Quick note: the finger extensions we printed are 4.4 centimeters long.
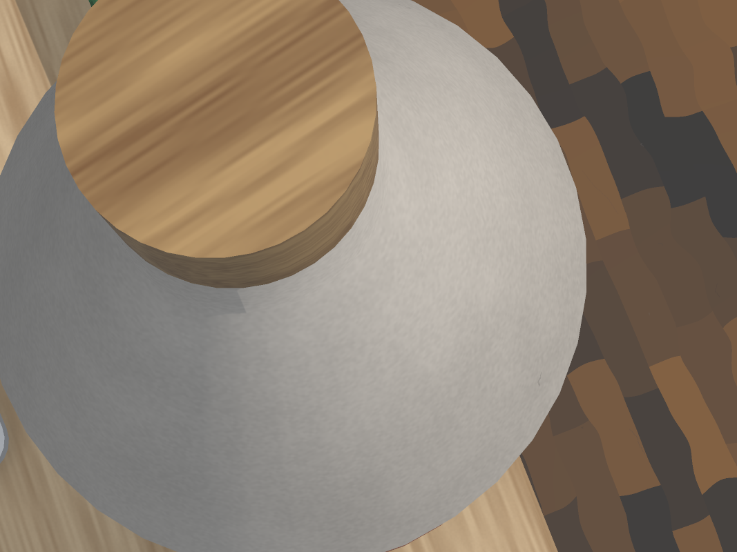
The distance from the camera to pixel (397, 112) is 16.8 centimeters.
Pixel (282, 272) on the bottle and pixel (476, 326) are 4.5 centimeters apart.
